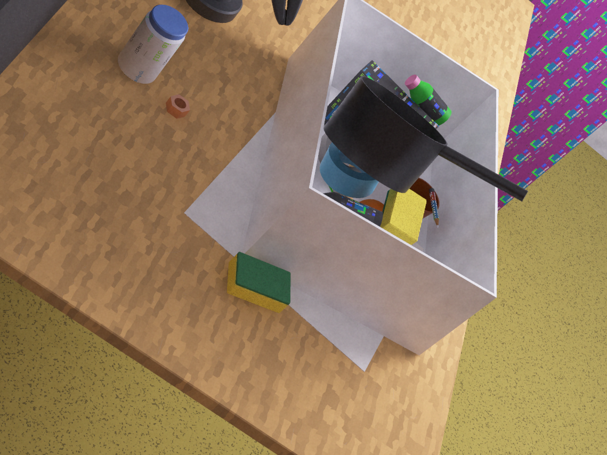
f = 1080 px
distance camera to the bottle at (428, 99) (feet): 7.2
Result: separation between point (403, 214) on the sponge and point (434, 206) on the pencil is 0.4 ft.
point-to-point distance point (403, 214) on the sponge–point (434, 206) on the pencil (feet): 0.4
